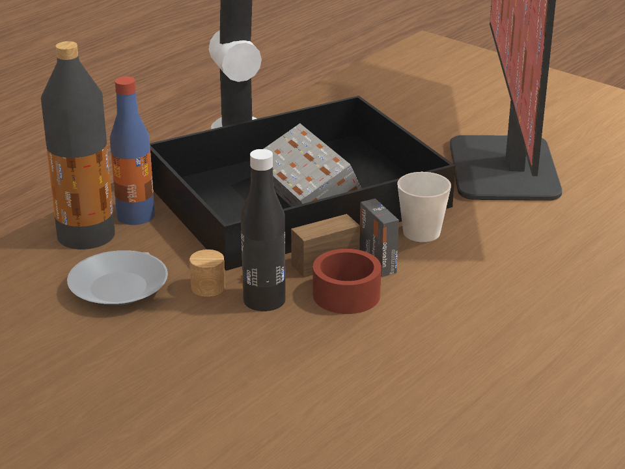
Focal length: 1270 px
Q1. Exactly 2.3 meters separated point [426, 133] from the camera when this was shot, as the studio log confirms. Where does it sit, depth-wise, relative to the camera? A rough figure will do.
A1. 2.3 meters.

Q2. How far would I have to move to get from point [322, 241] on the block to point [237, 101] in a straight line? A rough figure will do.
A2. 0.4 meters.

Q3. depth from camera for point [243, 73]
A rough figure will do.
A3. 2.2 meters.

